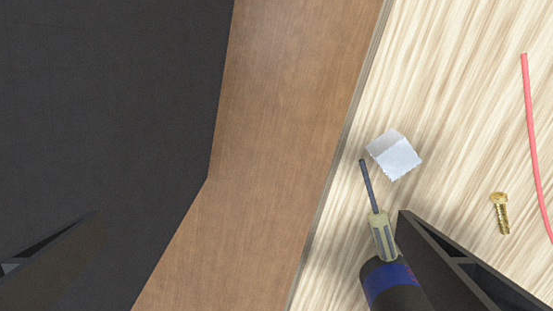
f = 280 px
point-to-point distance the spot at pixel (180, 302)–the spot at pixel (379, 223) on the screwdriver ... 161 centimetres.
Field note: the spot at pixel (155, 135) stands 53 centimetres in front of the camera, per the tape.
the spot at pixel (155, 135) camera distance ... 53 centimetres.
